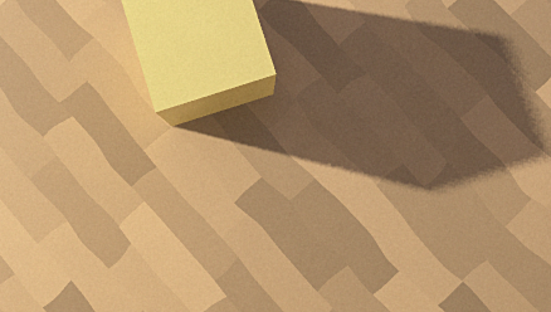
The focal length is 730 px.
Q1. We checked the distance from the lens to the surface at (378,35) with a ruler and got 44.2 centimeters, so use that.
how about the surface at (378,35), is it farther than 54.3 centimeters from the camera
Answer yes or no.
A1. no

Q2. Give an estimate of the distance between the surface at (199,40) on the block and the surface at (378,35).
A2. 12.5 centimeters

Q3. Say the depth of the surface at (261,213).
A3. 43.4 centimeters

